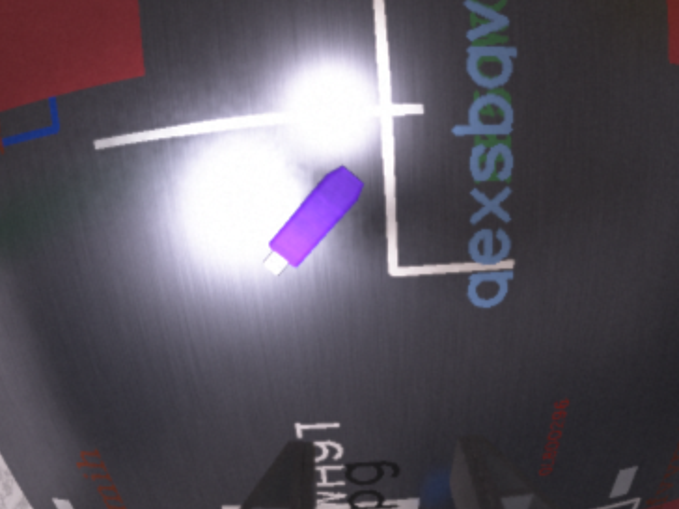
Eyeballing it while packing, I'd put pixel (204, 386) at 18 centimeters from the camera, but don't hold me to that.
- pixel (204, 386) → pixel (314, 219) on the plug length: 9 centimeters
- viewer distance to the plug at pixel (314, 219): 17 centimeters
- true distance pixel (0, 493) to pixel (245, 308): 64 centimeters
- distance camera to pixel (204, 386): 20 centimeters
